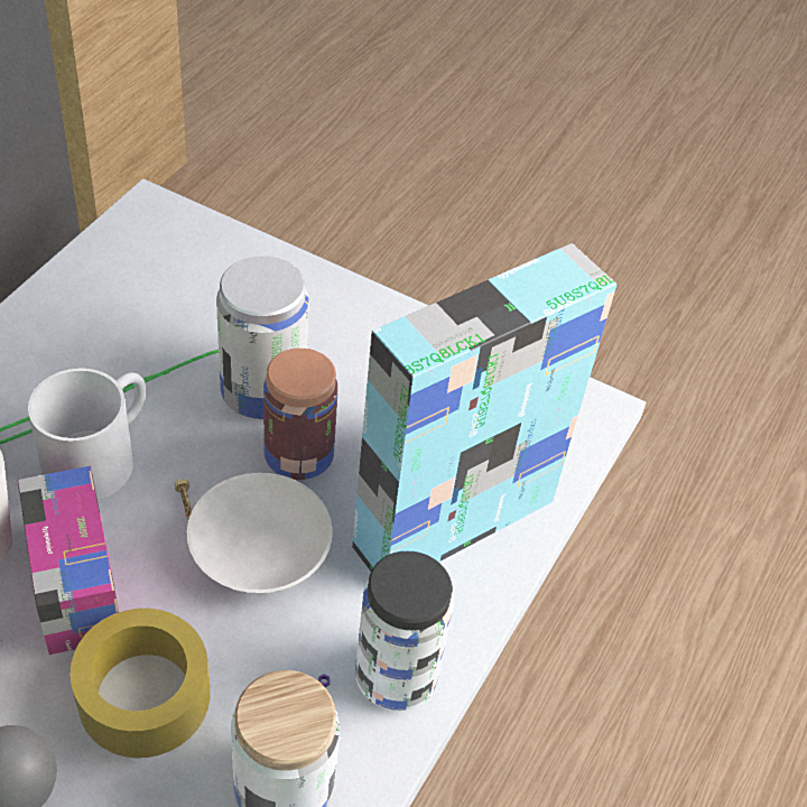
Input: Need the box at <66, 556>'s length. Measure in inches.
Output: 5.7
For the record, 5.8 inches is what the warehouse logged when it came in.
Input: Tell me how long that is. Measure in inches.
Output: 5.8
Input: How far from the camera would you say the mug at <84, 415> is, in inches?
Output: 47.8
